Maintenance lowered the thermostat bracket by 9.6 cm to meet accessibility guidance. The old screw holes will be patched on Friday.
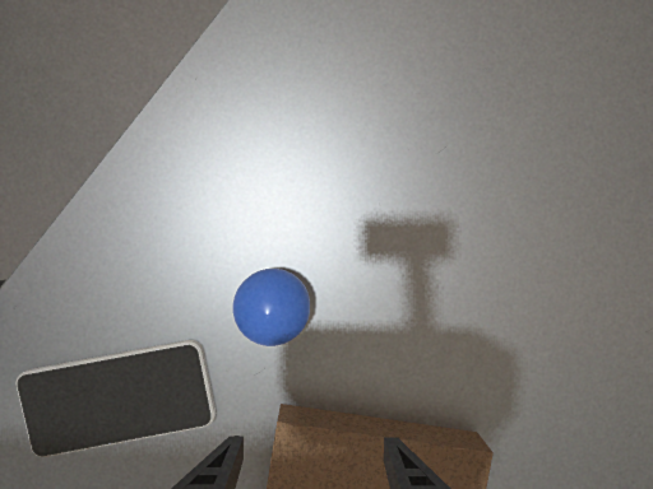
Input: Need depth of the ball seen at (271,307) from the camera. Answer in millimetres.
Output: 255 millimeters
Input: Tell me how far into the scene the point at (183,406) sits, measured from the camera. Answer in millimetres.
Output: 306 millimeters
